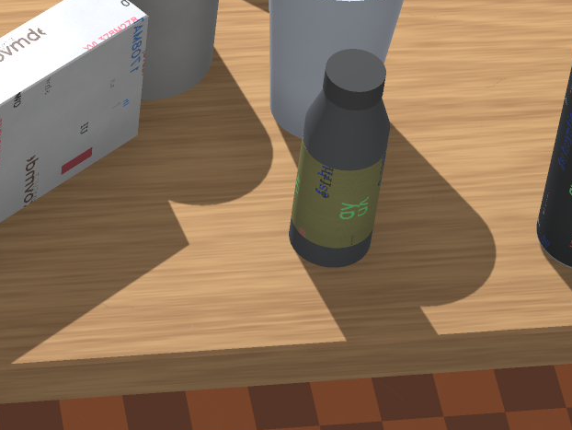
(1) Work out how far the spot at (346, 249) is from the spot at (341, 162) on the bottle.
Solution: Approx. 0.06 metres.
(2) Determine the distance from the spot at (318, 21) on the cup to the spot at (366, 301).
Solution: Approx. 0.14 metres.
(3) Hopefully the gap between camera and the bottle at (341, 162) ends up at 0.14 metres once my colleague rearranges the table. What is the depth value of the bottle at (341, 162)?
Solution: Approx. 1.68 metres.
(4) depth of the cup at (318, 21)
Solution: Approx. 1.72 metres.
